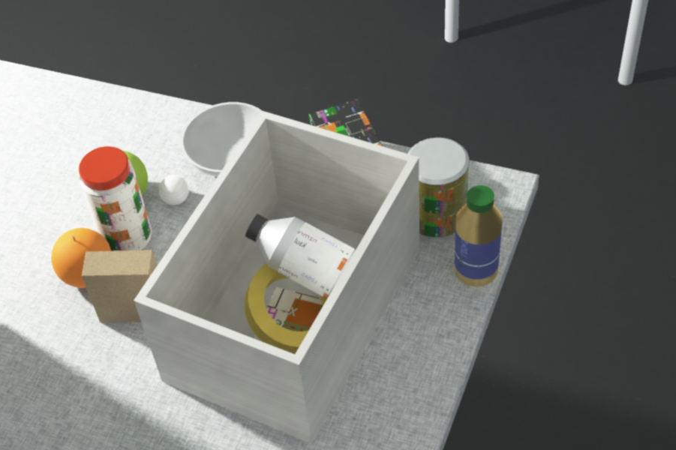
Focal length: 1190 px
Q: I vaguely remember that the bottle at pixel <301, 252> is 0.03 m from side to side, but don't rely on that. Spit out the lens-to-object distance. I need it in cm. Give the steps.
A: Physical size ≈ 6.3 cm
Edge pixels: (282, 274), (309, 225)
Size in the image = √((309 − 282)² + (274 − 225)²) = 56 px
Depth = focal length × physical size / size in the image = 1190 × 6.3 / 56 = 133.9 cm
